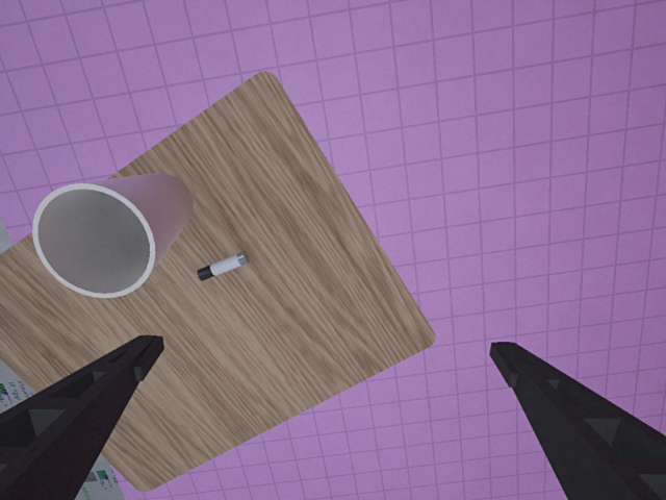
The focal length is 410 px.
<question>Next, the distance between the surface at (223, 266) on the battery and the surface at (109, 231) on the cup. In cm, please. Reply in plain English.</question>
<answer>It comes to 8.7cm.</answer>
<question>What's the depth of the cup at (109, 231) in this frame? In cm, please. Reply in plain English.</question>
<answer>I'd say 29.8cm.</answer>
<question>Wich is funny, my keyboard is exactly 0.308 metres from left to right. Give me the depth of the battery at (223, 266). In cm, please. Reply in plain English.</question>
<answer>It's 34.3cm away.</answer>
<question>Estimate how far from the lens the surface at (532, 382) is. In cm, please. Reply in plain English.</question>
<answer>Its depth is about 9.1cm.</answer>
